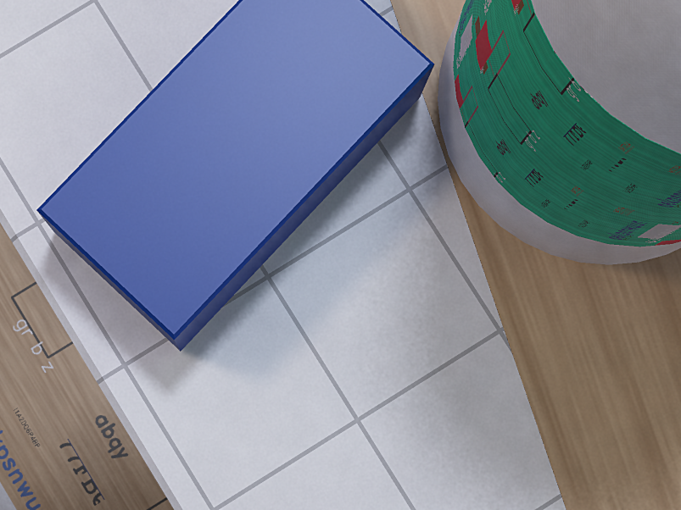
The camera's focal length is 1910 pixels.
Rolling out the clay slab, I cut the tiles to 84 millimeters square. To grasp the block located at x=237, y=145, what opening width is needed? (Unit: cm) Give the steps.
Depth ≈ 47.0 cm
Edge pixels: (167, 75), (311, 211)
Apparent size = √((311 - 167)² + (211 - 75)²) = 198 px
Physical size = depth · apparent size / focal length = 47.0 · 198 / 1910 = 4.9 cm
